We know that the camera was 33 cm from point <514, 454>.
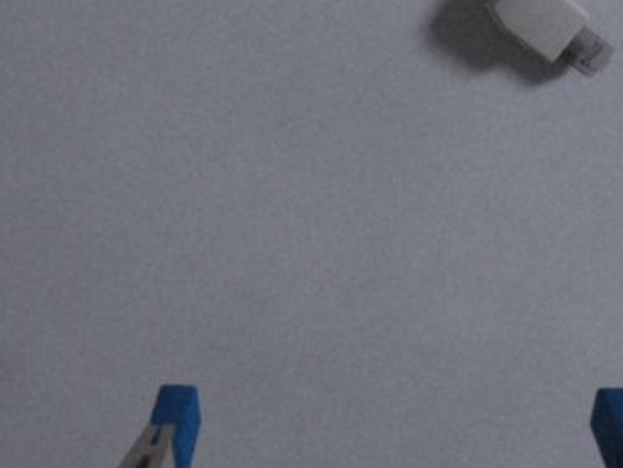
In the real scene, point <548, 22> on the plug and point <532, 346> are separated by 13 cm, point to point.
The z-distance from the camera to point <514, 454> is 33 cm.
